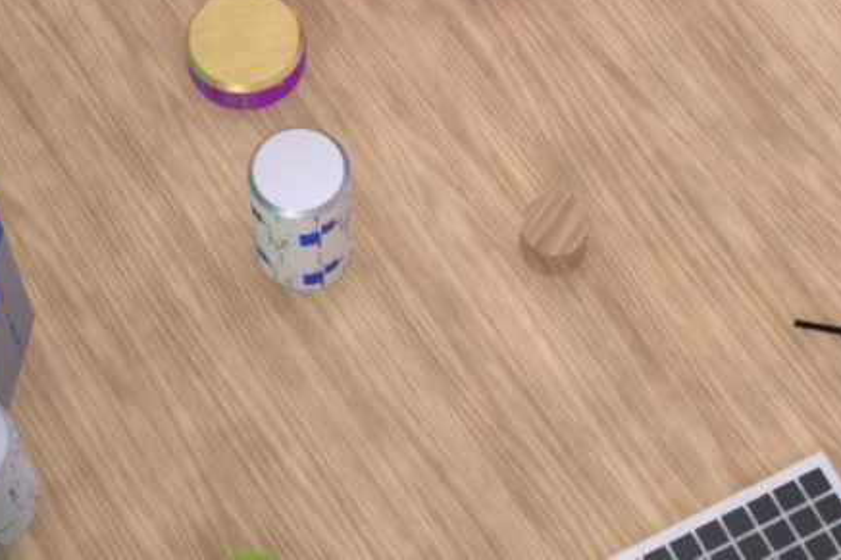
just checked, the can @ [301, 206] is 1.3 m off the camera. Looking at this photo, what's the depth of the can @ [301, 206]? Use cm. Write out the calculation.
Depth = 130.0 cm (as stated)
So the depth is 130.0 cm.
